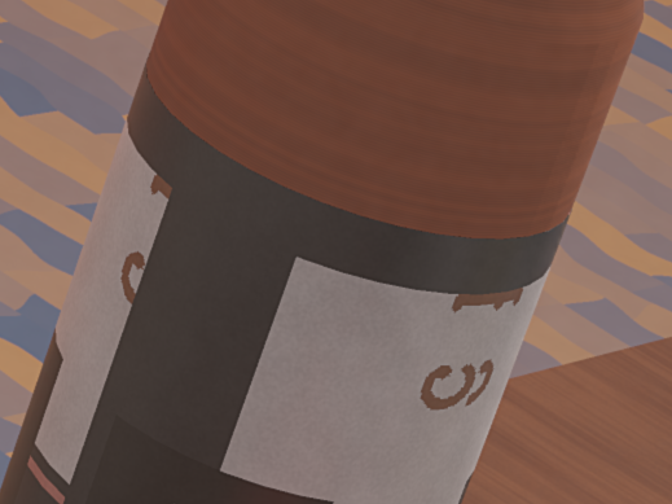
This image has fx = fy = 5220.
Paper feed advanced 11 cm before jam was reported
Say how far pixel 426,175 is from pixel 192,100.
approximately 4.2 cm
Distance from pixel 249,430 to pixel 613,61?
approximately 8.5 cm
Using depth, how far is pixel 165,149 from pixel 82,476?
approximately 5.9 cm
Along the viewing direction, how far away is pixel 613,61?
approximately 85.6 cm
